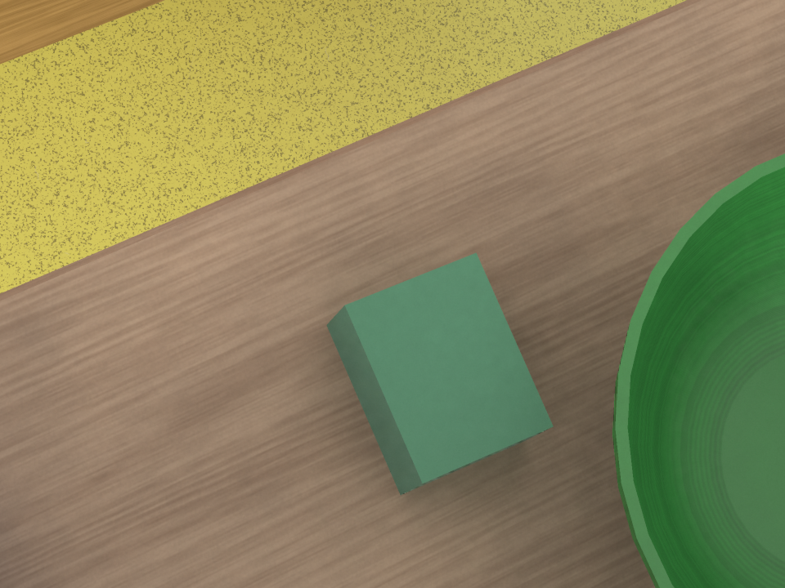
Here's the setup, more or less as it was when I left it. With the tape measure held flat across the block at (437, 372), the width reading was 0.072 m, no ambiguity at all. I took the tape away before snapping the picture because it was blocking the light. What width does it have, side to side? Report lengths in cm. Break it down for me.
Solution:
True size ≈ 7.2 cm (as stated)
No estimate is needed, so the answer is 7.2 cm.
